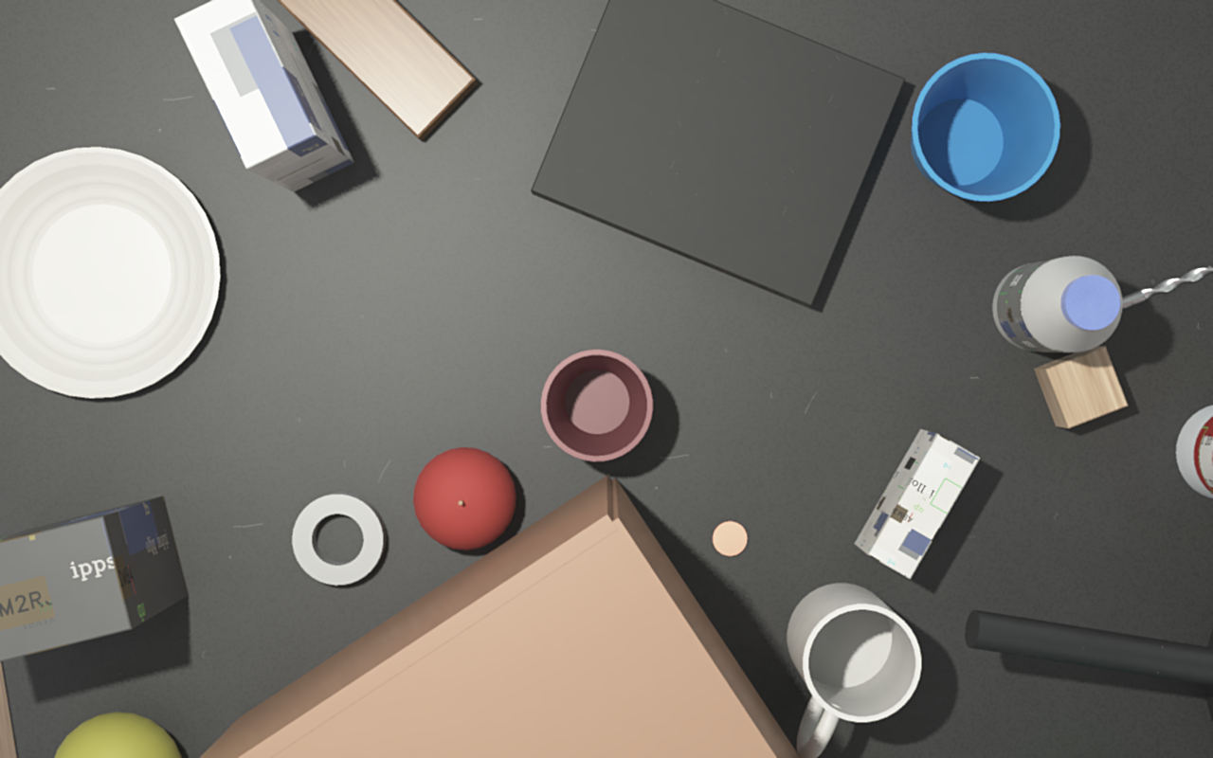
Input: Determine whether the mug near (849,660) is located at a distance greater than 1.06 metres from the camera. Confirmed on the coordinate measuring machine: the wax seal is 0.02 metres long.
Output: Yes
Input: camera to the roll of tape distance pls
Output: Approx. 1.33 metres
